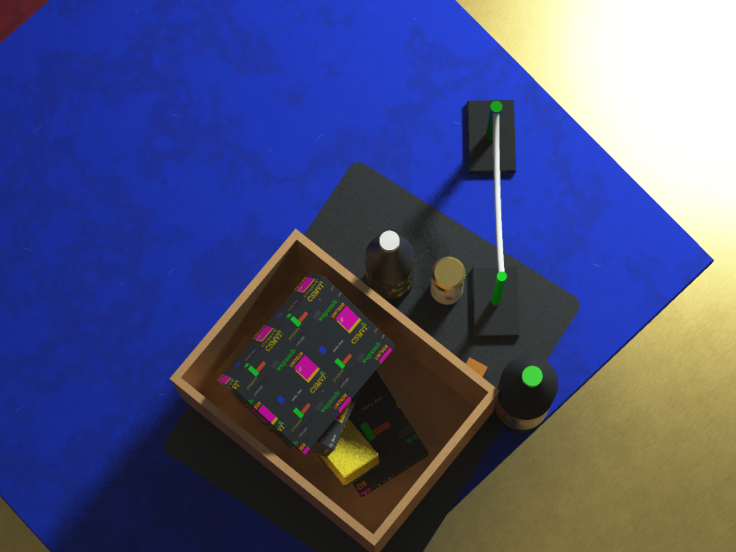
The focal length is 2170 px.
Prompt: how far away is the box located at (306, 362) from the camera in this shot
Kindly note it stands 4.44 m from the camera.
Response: No need to estimate: it's 4.44 m.

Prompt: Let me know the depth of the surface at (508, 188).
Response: It's 4.87 m away.

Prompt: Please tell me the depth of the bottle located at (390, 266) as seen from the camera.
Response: It's 4.53 m away.

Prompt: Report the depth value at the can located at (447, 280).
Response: It's 4.64 m away.

